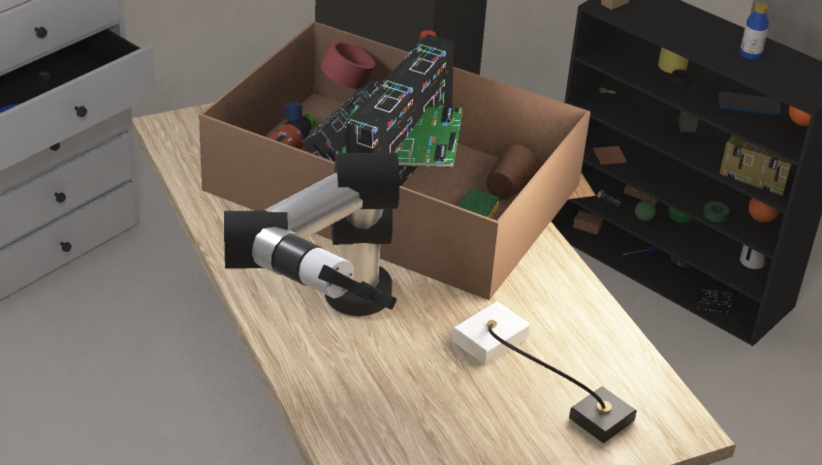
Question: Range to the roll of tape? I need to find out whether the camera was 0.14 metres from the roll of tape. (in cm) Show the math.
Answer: True size ≈ 9.1 cm
Opposite edges: (326, 53), (368, 75)
Size in pixels = √((368 - 326)² + (75 - 53)²) = 47 px
Focal length ≈ 1460 px
Depth = focal length × true size / size in pixels = 1460 × 9.1 / 47 = 282.7 cm
